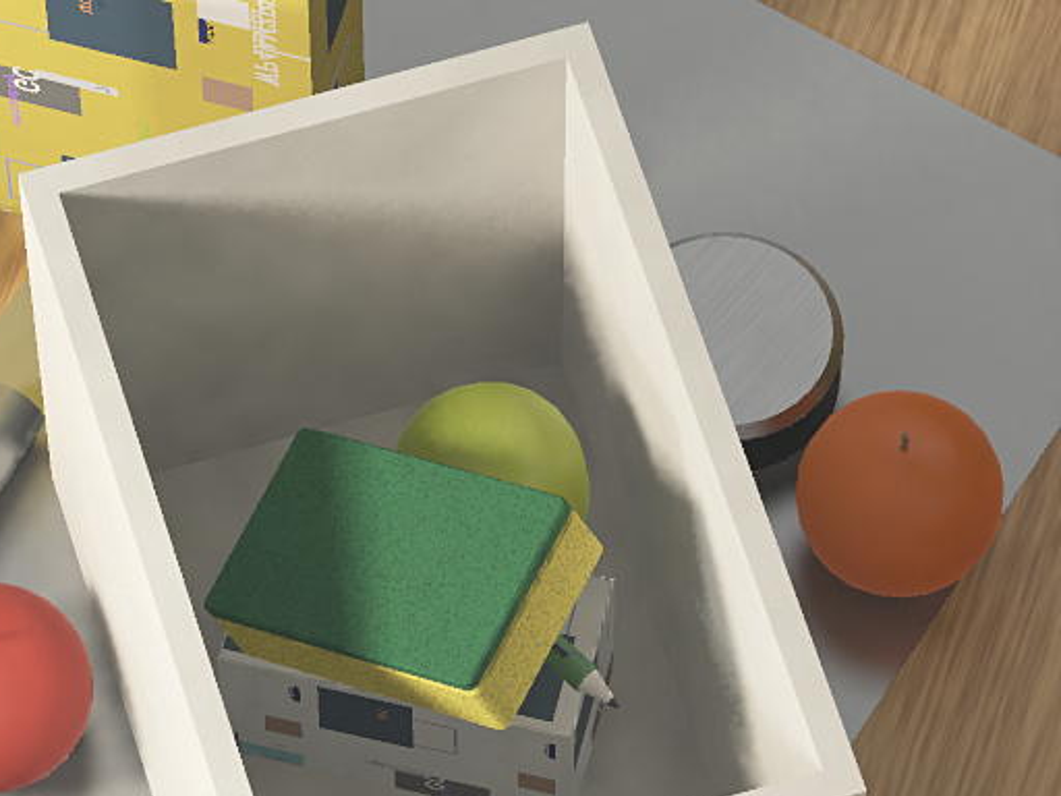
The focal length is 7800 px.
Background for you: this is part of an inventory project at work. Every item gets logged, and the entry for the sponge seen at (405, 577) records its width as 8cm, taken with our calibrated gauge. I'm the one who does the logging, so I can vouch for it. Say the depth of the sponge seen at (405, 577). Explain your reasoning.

Real size = 8.0 cm (as stated)
Endpoints: (369, 691), (437, 463)
Apparent size = √((437 − 369)² + (691 − 463)²) = 238 px
Depth = focal length × real size / apparent size = 7800 × 8.0 / 238 = 262.2 cm
